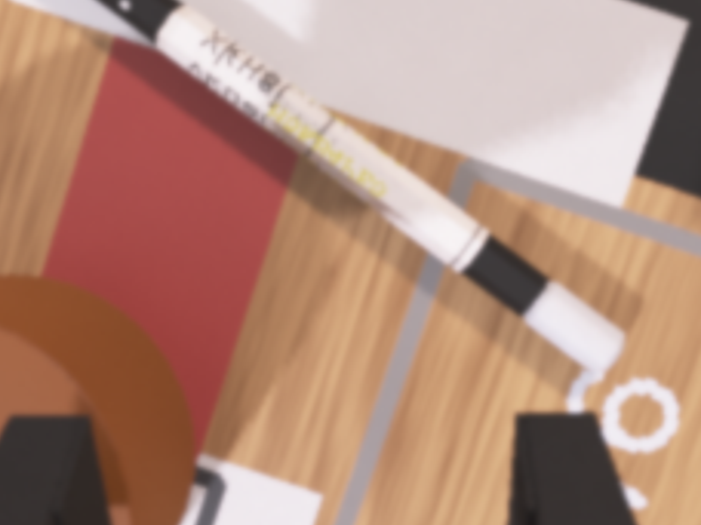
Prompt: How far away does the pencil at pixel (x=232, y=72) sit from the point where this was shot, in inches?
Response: 6.7 inches.

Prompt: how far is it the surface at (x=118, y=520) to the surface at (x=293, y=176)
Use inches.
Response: 2.4 inches.

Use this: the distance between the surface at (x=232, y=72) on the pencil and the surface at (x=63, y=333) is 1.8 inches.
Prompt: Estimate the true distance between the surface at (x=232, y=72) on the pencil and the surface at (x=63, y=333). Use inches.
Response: 1.8 inches.

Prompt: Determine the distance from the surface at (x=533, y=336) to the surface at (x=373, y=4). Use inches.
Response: 2.2 inches.

